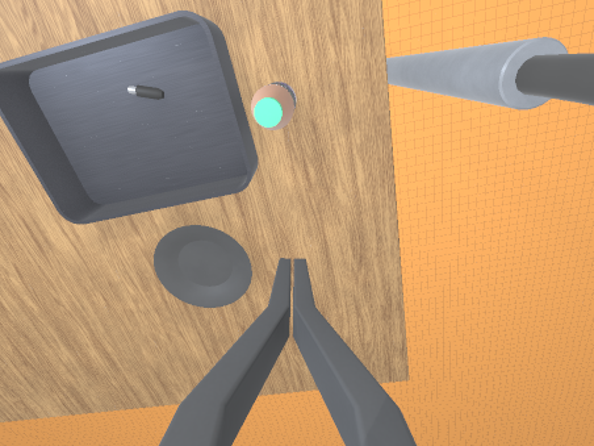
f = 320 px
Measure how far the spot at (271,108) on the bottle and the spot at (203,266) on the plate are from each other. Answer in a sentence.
A string stretched from the spot at (271,108) on the bottle to the spot at (203,266) on the plate would measure 372 mm.

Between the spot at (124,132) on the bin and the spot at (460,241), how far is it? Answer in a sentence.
The vector from the spot at (124,132) on the bin to the spot at (460,241) has a length of 1513 mm.

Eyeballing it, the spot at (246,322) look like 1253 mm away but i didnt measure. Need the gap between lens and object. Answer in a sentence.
In camera coordinates, the spot at (246,322) has a depth of 673 mm.

